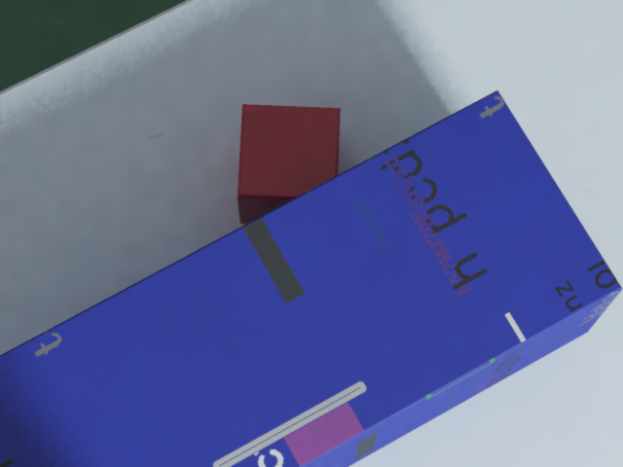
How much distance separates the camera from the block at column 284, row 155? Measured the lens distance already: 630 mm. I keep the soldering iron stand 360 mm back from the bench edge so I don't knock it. 630 mm
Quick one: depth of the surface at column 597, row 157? Approx. 671 mm
